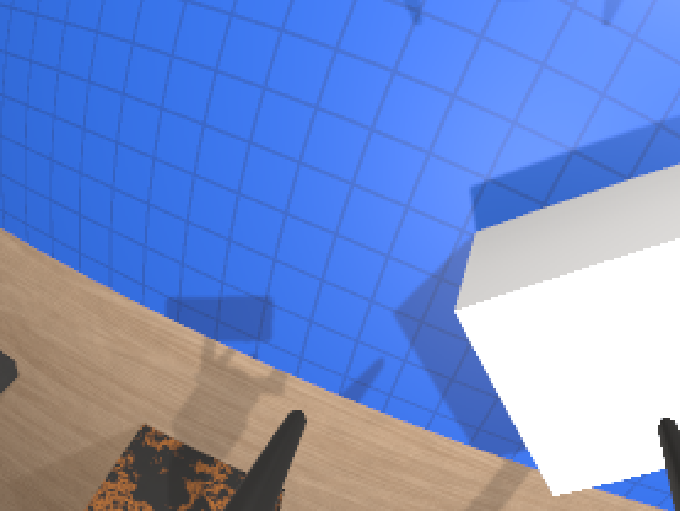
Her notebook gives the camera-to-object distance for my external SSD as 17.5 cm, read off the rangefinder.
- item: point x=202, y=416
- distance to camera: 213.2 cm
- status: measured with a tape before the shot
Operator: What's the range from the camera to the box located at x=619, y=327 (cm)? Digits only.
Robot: 28
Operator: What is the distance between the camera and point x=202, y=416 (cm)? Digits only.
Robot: 213.2
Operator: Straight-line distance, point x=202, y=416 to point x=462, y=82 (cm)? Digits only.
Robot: 204
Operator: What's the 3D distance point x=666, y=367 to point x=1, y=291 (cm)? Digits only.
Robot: 274.2
